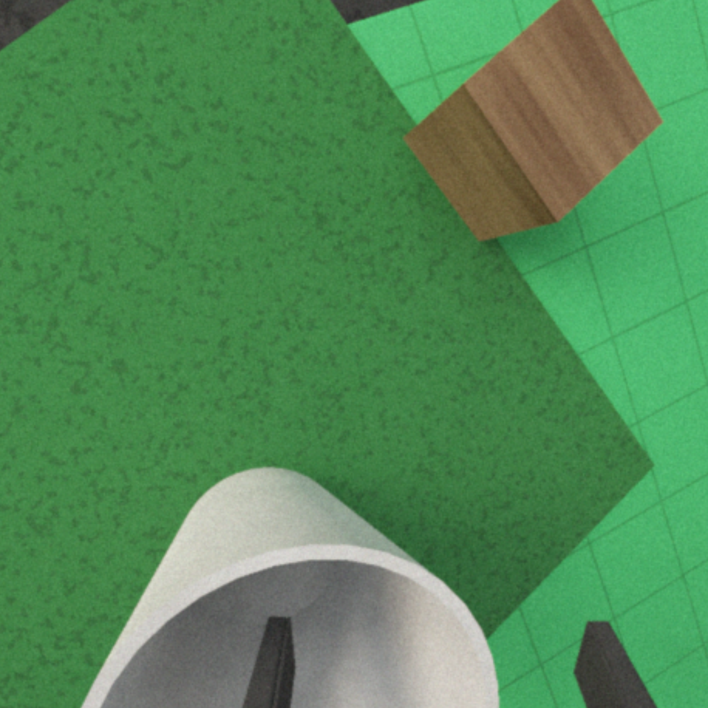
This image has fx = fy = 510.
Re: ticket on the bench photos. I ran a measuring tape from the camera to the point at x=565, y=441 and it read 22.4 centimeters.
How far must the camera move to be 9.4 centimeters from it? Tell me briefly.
Going by the figure you gave, it's 13 centimeters.
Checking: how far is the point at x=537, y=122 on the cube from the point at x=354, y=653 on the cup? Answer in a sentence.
Taking depth into account, the point at x=537, y=122 on the cube and the point at x=354, y=653 on the cup are 17.5 centimeters apart.
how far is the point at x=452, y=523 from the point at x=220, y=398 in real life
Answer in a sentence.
A string stretched from the point at x=220, y=398 to the point at x=452, y=523 would measure 10.8 centimeters.
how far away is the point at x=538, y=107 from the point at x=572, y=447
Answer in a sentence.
The direct distance between the point at x=572, y=447 and the point at x=538, y=107 works out to 14.1 centimeters.
